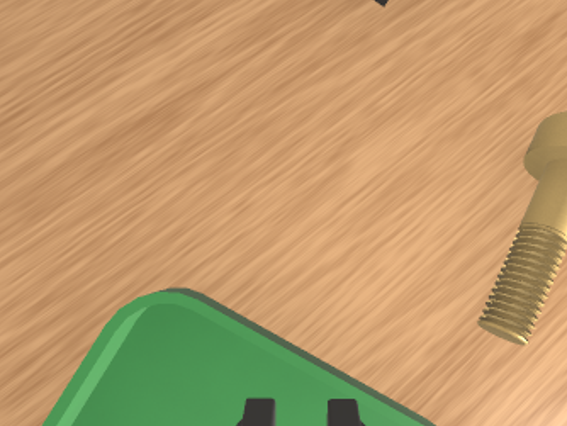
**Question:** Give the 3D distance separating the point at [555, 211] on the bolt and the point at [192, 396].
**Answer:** That's roughly 16 cm.

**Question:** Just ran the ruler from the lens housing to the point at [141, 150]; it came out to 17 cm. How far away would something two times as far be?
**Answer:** It works out to 34 cm.

